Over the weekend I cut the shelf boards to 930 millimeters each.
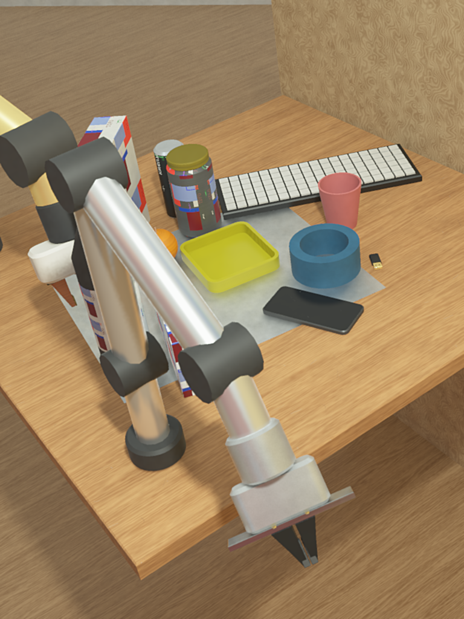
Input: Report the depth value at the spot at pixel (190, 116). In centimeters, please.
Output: 364.1 cm.
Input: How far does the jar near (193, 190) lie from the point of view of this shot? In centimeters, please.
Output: 140.5 cm.
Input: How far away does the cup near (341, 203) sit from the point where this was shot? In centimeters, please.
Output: 138.1 cm.
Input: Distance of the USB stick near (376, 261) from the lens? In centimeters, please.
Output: 133.3 cm.
